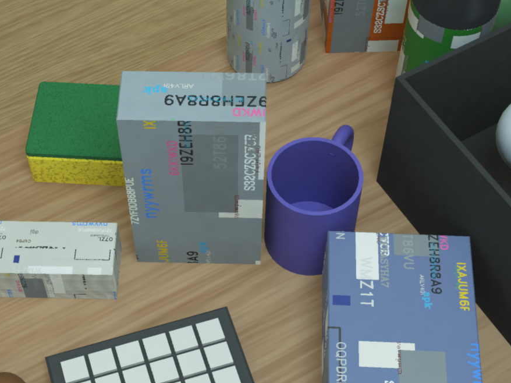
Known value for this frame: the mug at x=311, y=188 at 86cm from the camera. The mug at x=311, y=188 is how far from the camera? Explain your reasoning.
Distance from the camera = 86.0 cm (given)
So the depth is 86.0 cm.
